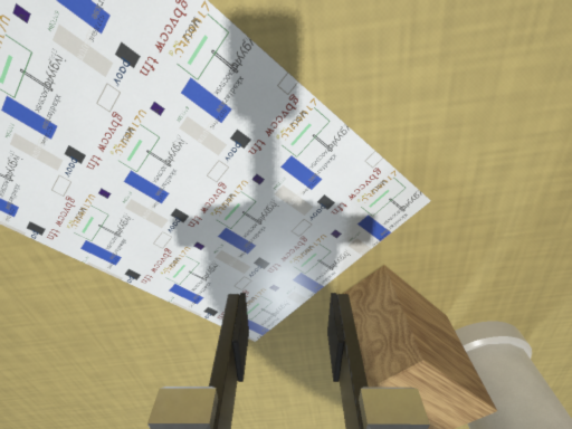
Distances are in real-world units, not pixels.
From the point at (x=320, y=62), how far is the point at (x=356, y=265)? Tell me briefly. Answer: Just about 16 centimetres.
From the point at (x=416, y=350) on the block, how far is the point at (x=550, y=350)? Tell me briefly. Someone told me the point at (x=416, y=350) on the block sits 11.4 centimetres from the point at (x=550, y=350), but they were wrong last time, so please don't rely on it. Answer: Roughly 25.2 centimetres in a straight line.
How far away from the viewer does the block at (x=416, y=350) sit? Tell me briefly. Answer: Roughly 20.9 centimetres.
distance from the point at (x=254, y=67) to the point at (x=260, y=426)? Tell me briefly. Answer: ~43.1 centimetres
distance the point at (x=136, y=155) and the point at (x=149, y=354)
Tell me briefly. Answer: Approximately 21.9 centimetres.
